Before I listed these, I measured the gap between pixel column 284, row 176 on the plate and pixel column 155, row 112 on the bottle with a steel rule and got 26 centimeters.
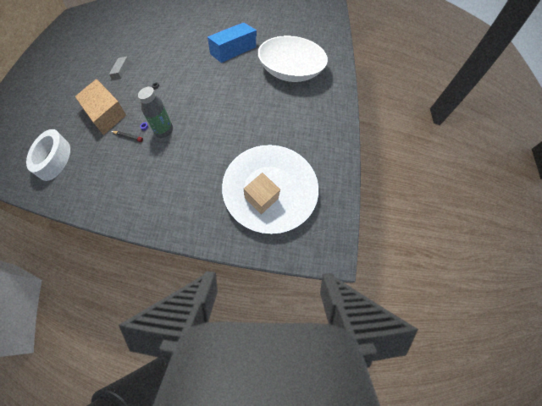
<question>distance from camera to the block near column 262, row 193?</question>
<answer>approx. 38.9 centimeters</answer>
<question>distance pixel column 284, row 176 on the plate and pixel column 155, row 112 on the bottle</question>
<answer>26 centimeters</answer>
